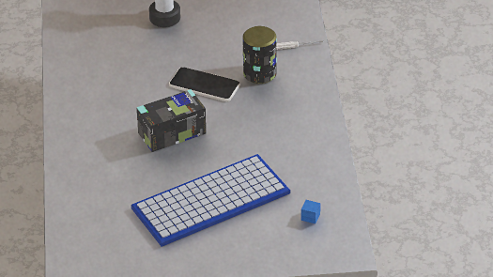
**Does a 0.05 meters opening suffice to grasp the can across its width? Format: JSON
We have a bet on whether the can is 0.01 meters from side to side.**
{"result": false}

